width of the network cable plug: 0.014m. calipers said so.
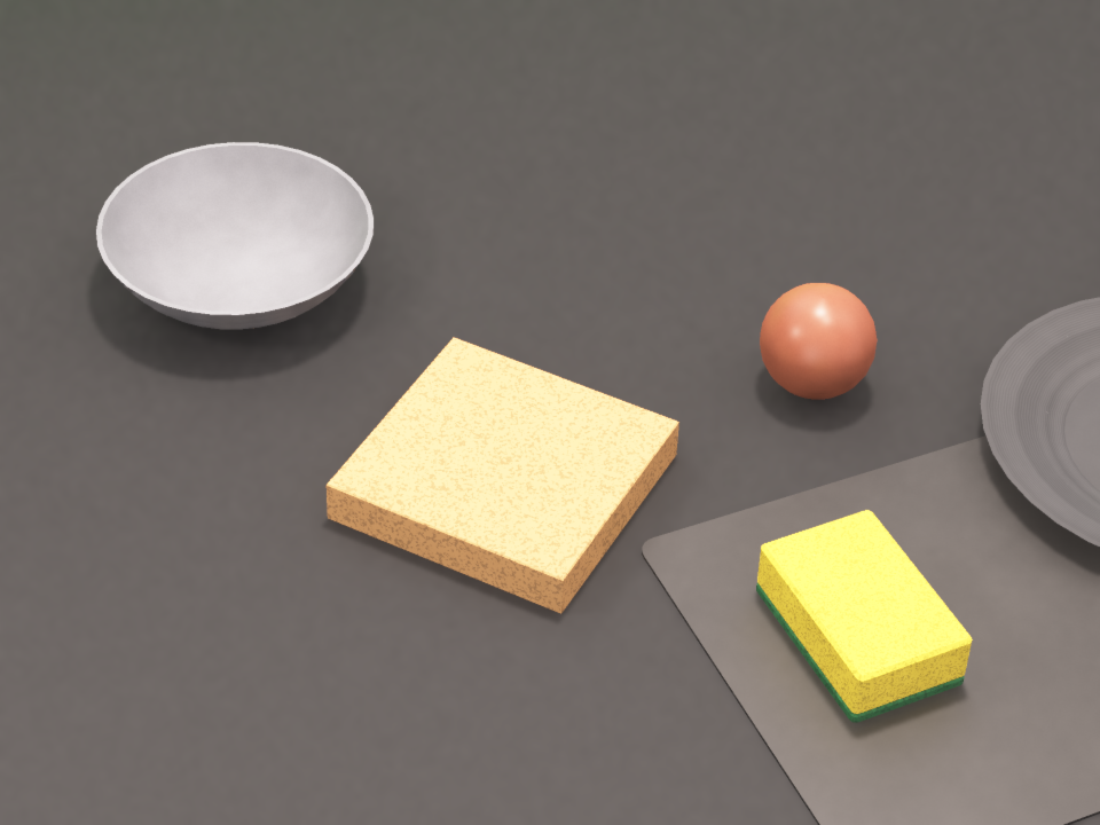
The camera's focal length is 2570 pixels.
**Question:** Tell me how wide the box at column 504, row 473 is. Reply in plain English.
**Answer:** The width of the box at column 504, row 473 is 0.15m.

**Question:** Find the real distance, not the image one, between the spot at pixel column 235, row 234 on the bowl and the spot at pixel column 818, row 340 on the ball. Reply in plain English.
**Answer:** Straight-line distance, the spot at pixel column 235, row 234 on the bowl to the spot at pixel column 818, row 340 on the ball: 0.37m.

